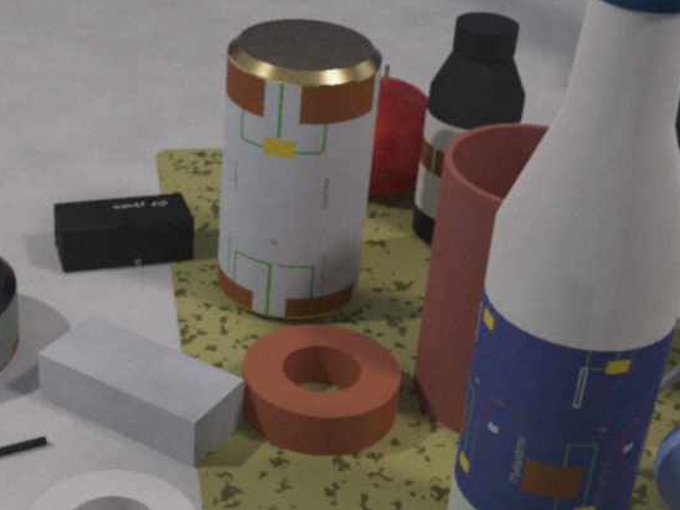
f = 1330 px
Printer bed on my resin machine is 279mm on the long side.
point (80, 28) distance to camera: 882mm
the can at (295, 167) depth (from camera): 557mm
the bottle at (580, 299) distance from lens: 387mm
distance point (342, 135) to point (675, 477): 190mm
